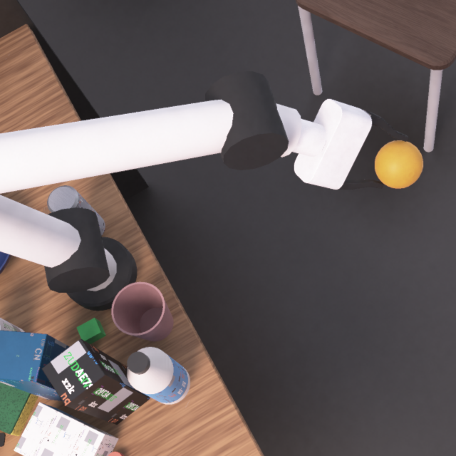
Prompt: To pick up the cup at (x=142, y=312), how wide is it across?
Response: 0.1 metres

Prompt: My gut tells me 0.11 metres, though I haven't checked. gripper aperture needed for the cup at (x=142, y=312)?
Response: 0.1 metres

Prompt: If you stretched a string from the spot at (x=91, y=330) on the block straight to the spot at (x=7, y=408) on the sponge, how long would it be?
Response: 0.18 metres

